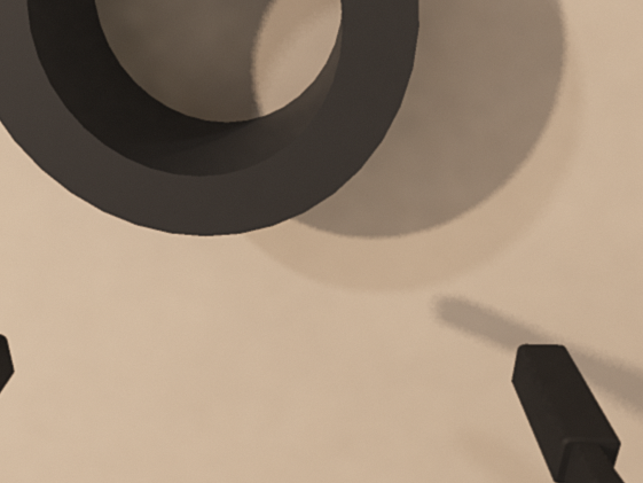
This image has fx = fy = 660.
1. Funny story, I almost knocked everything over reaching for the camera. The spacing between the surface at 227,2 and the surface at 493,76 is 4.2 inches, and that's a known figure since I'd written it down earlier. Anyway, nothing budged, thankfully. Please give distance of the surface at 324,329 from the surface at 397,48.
Roughly 6.2 inches
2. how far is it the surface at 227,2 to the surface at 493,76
4.2 inches
